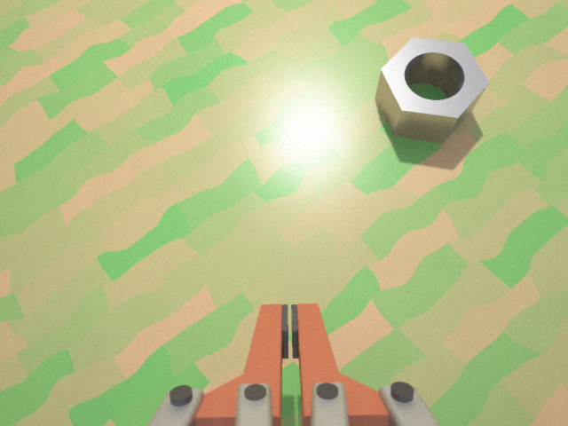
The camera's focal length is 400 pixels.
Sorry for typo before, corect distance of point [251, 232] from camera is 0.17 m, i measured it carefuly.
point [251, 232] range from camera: 0.17 m
